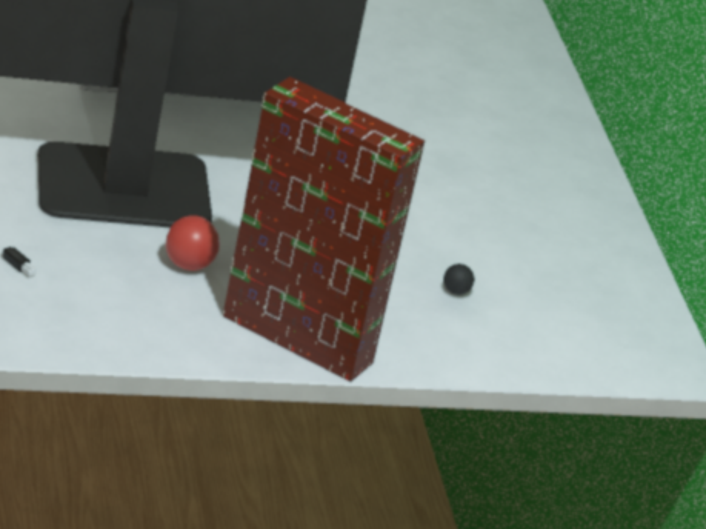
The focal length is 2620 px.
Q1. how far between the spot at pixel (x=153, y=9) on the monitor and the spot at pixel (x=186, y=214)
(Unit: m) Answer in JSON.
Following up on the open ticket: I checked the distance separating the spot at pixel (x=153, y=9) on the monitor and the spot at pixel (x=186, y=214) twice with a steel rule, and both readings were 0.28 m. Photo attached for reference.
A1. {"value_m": 0.28}

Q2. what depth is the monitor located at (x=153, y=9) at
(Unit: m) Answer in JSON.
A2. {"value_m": 3.15}

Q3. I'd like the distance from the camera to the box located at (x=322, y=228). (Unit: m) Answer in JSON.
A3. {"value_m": 2.99}

